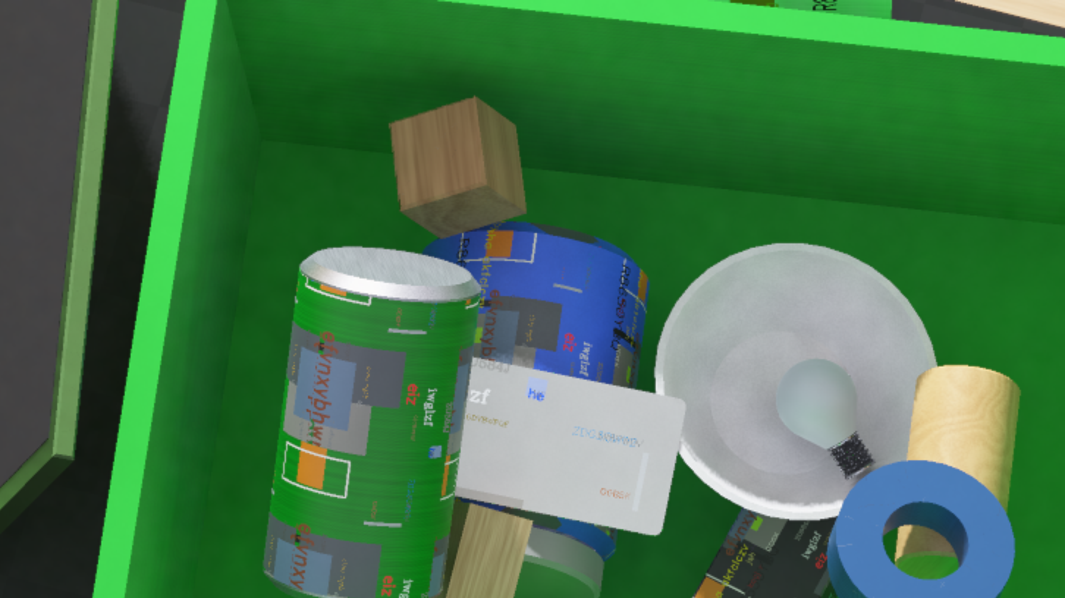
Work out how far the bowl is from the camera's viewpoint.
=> about 7.4 feet
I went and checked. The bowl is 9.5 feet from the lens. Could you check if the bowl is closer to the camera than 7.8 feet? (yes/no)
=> no
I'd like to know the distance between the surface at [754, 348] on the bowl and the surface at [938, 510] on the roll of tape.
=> about 0.6 feet
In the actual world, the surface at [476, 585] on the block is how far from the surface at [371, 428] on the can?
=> about 0.4 feet
